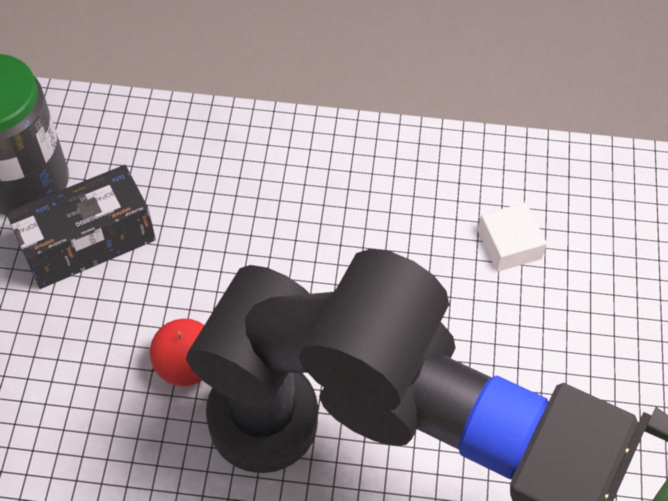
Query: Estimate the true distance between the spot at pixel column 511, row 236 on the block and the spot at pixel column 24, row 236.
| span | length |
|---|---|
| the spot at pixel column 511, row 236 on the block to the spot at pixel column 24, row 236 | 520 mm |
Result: 520 mm
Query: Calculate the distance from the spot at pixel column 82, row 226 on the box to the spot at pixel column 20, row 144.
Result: approximately 105 mm
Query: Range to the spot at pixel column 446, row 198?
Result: approximately 1285 mm
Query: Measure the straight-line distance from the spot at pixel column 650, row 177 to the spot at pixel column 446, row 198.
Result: approximately 241 mm
